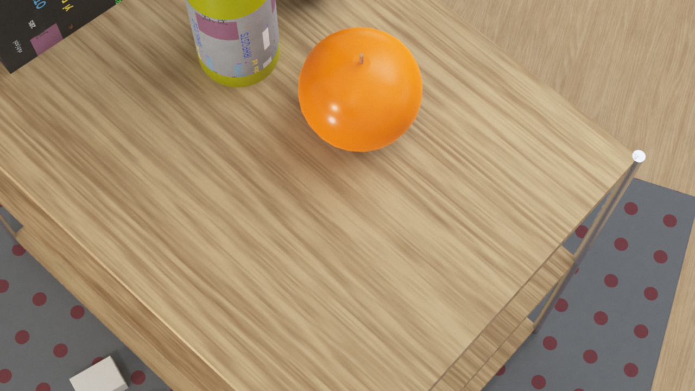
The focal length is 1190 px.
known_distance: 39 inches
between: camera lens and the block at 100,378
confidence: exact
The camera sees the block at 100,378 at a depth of 39 inches.
